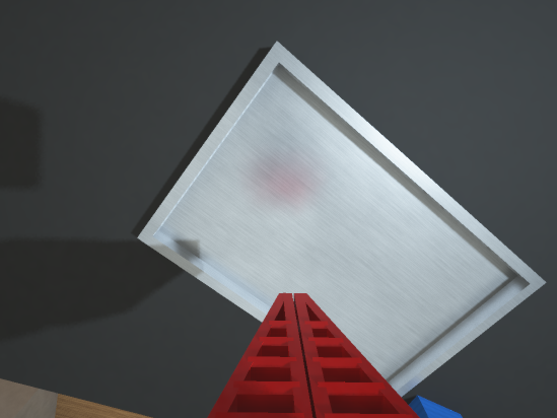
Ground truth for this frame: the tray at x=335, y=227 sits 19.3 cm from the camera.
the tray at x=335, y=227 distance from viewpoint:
19.3 cm
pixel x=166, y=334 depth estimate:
22.1 cm
